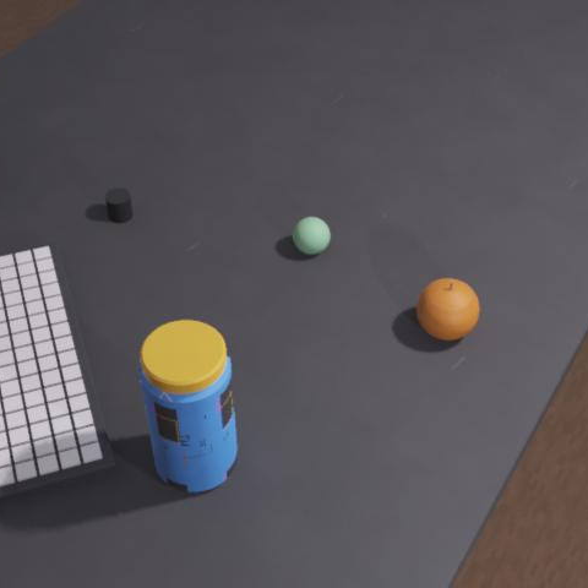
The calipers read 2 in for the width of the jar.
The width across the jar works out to 2 in.
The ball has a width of 1 in.
